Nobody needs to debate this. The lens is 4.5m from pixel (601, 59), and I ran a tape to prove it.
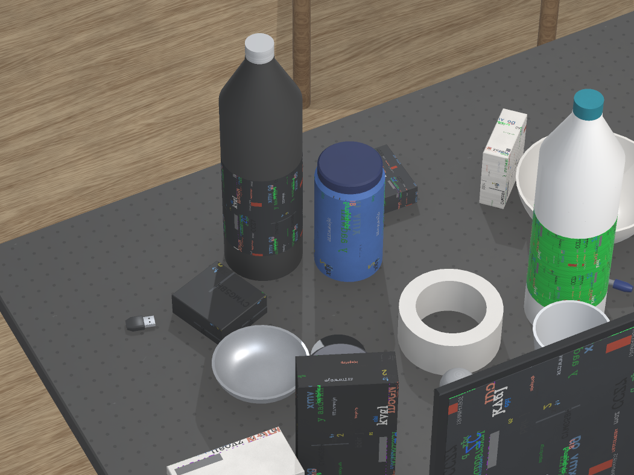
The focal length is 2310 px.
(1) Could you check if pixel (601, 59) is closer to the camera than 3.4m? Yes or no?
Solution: no
